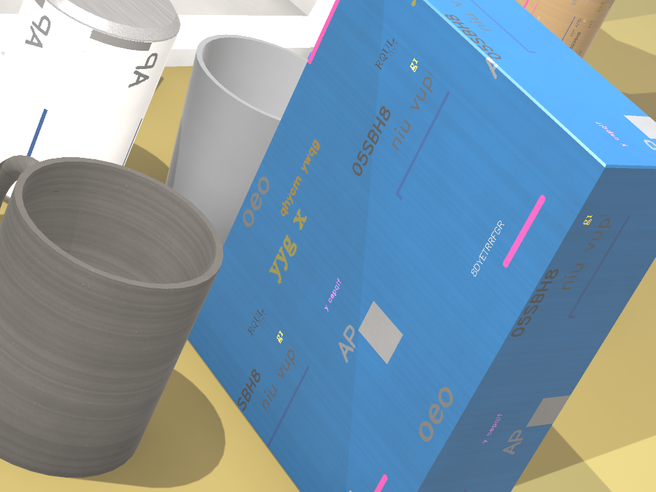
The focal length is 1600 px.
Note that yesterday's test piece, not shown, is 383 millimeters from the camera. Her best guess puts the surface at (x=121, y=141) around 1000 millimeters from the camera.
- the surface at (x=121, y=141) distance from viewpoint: 779 millimeters
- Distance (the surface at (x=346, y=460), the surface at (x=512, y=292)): 118 millimeters
